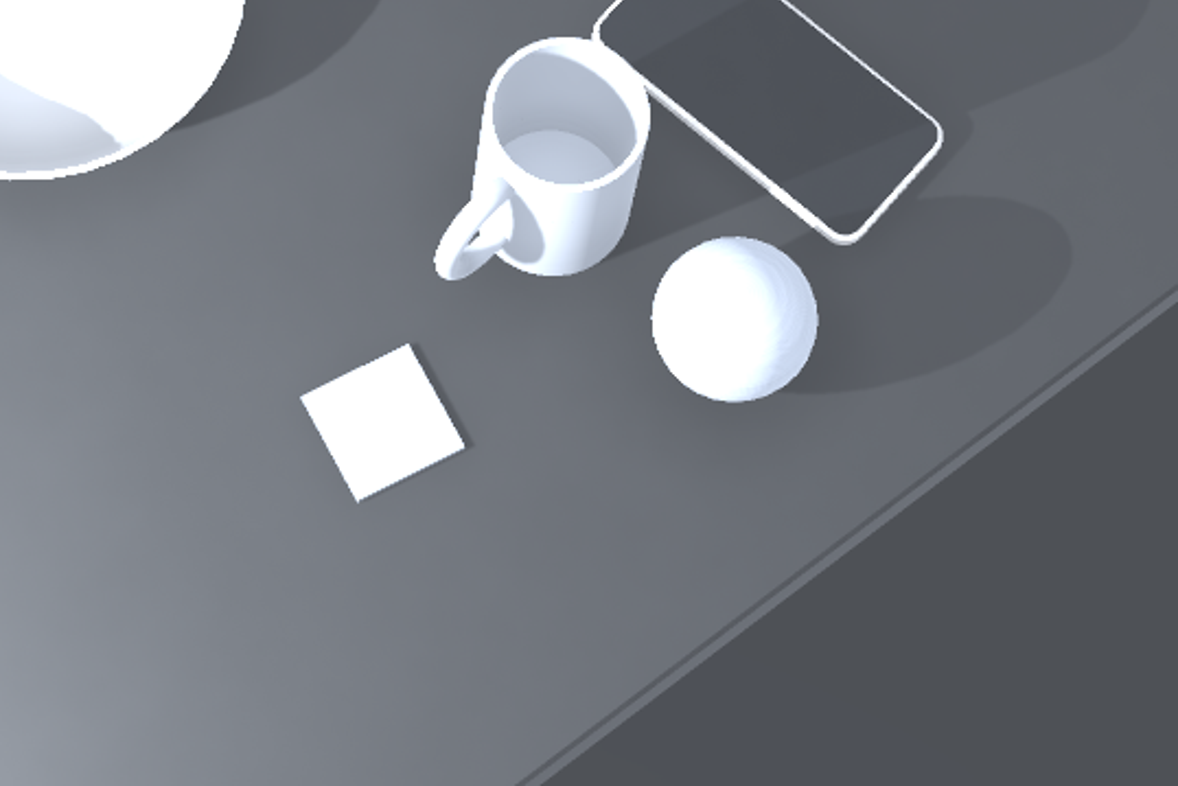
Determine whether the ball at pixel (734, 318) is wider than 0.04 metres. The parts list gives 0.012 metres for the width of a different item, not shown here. Yes
